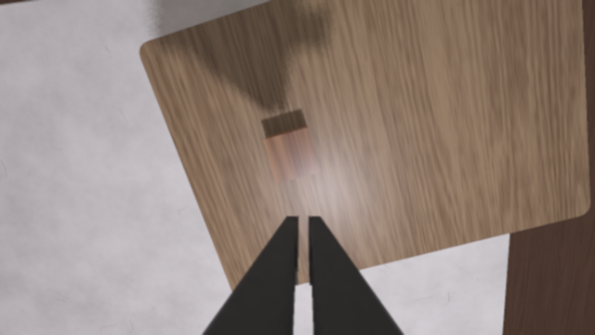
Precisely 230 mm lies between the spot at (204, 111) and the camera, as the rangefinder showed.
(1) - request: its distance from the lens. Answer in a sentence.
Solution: The z-distance from the camera to the spot at (204, 111) is 230 mm.
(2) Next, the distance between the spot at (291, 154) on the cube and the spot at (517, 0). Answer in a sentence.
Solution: Between the spot at (291, 154) on the cube and the spot at (517, 0), the distance is 234 mm.
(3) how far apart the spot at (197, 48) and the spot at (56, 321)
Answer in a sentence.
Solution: The segment joining the spot at (197, 48) and the spot at (56, 321) has a length of 349 mm.
